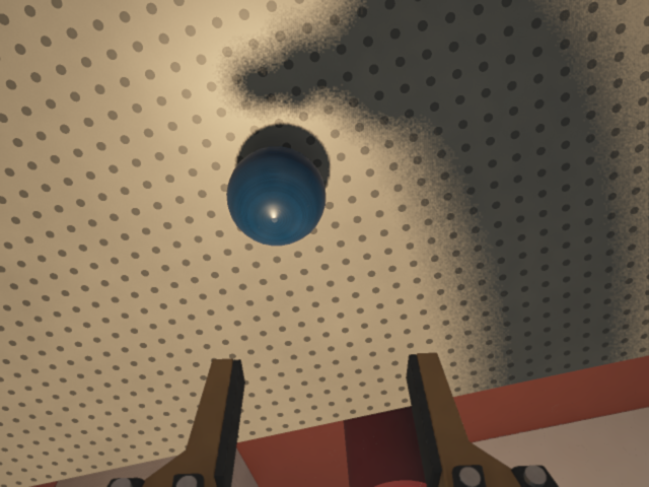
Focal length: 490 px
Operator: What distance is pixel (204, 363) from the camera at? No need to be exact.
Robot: 0.38 m
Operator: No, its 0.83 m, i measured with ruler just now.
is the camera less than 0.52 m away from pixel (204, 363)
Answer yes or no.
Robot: no
